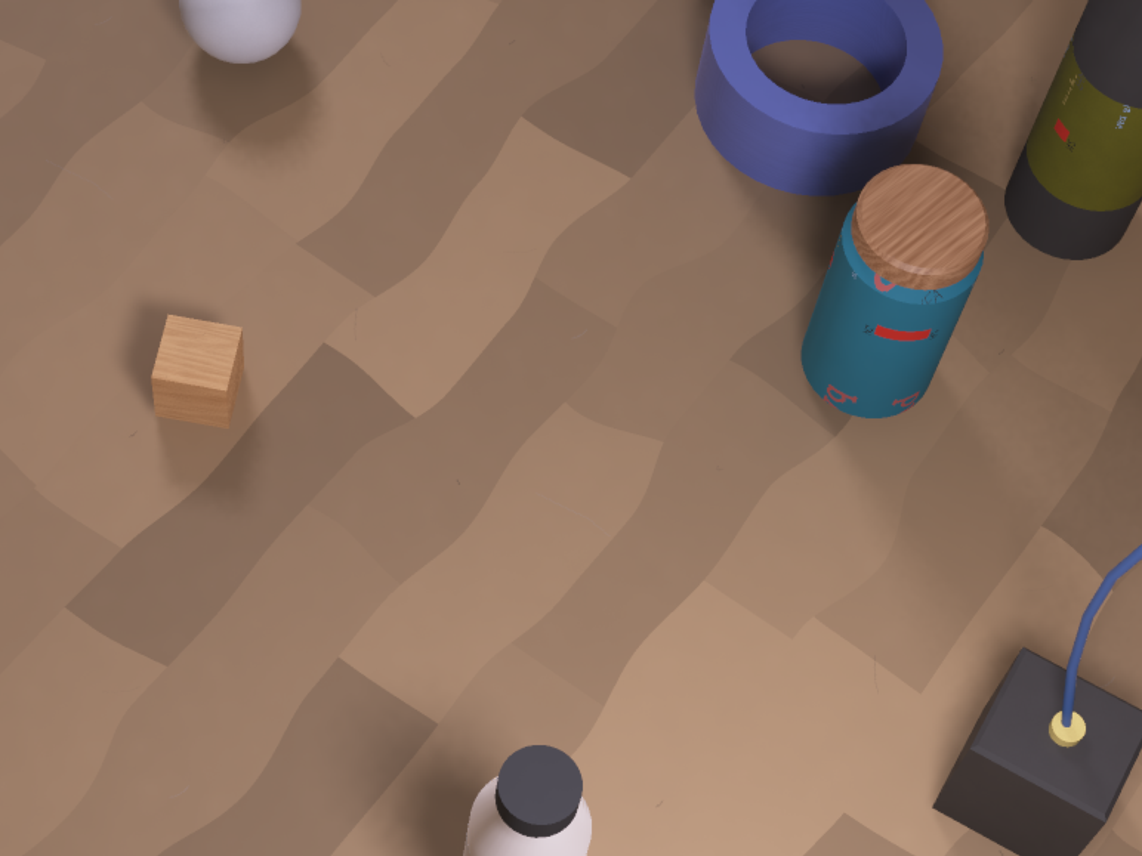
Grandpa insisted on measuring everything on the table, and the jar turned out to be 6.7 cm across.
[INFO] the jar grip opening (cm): 6.7
